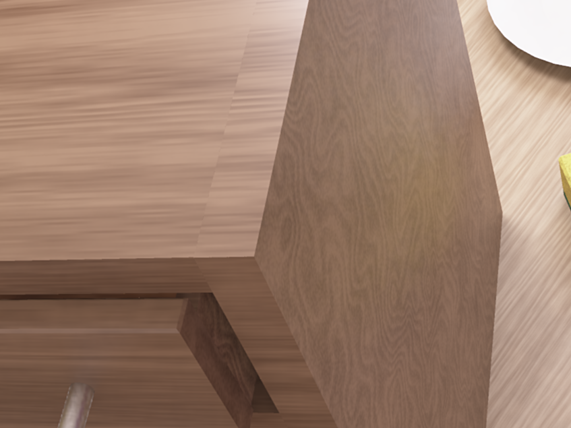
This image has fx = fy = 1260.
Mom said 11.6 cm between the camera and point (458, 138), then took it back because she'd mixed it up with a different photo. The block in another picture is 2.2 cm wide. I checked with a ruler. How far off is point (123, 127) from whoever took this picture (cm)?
38.9
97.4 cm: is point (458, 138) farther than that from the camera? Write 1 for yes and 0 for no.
0
